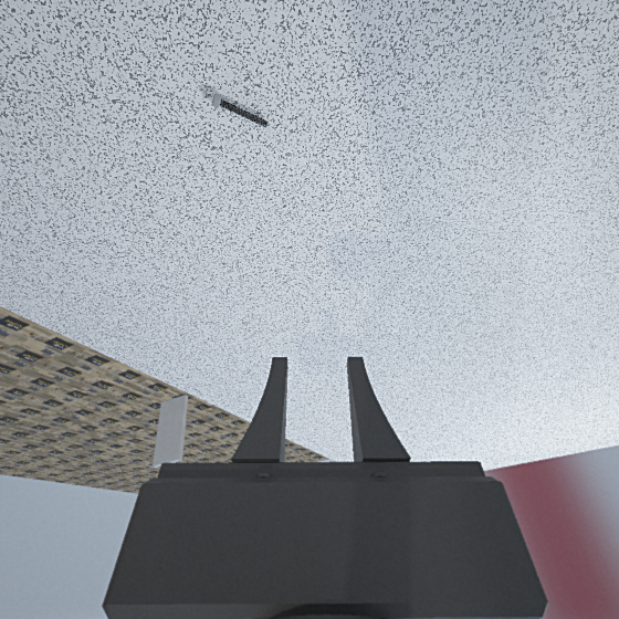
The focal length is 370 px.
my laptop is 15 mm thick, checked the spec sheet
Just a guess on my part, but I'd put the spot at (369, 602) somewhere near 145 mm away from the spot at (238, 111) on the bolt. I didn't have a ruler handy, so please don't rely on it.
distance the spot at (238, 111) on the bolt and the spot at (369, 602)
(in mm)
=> 217 millimetres
